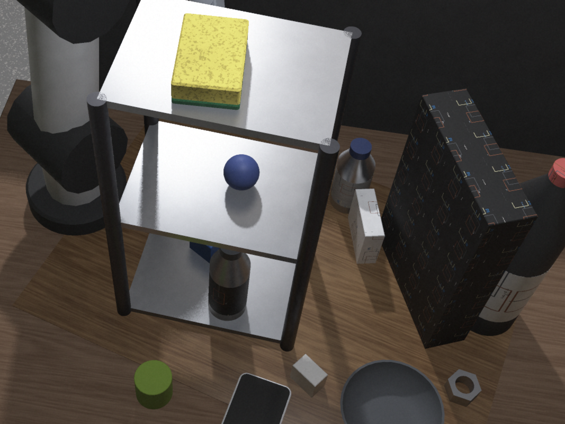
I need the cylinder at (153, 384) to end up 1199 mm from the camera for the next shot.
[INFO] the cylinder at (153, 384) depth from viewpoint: 989 mm
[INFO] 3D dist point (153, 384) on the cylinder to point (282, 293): 227 mm
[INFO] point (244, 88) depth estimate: 791 mm
